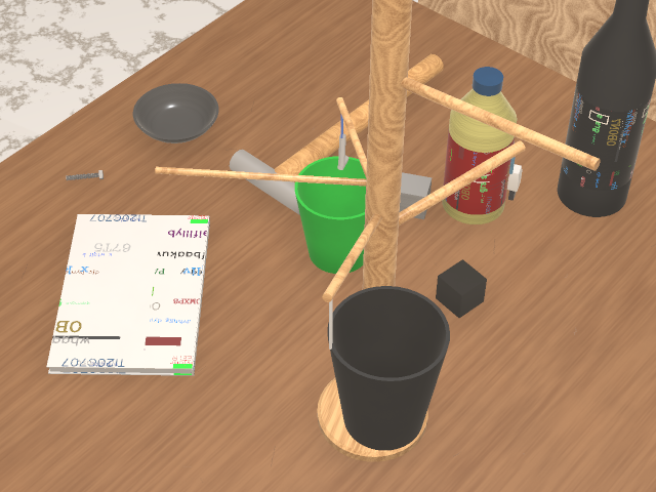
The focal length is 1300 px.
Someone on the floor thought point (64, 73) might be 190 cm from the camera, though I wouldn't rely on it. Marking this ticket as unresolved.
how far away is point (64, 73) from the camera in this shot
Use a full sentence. Point (64, 73) sits 304.5 cm from the camera.
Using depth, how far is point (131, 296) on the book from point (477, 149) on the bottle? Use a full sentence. A straight line from point (131, 296) on the book to point (477, 149) on the bottle would be 37.8 cm long.
